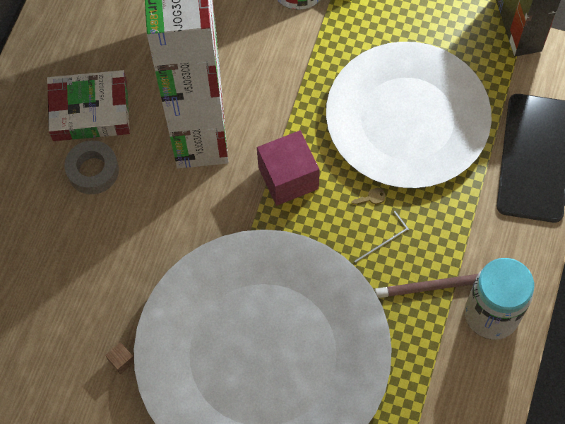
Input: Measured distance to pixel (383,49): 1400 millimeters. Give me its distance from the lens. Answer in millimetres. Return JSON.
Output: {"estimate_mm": 1400}
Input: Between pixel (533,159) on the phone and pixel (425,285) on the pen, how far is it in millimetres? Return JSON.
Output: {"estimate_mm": 205}
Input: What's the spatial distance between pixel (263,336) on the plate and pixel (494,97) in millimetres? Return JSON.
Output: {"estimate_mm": 402}
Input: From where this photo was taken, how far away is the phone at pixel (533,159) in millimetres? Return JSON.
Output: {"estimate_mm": 1352}
